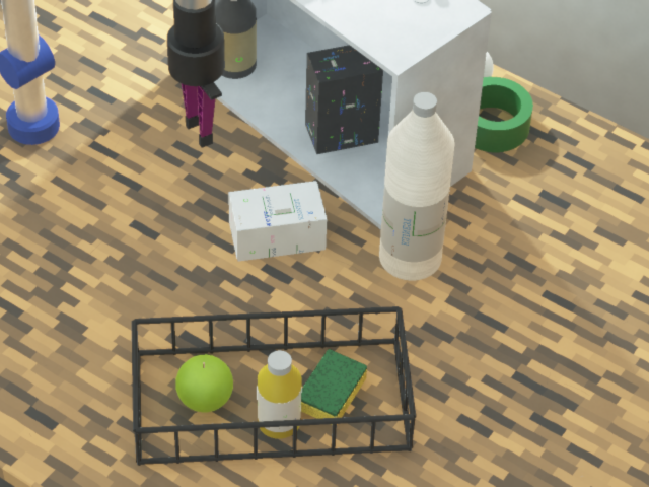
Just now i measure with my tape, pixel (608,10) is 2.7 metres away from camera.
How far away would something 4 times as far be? 10.8 metres
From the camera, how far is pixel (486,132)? 2.46 metres
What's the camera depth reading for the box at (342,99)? 2.4 metres
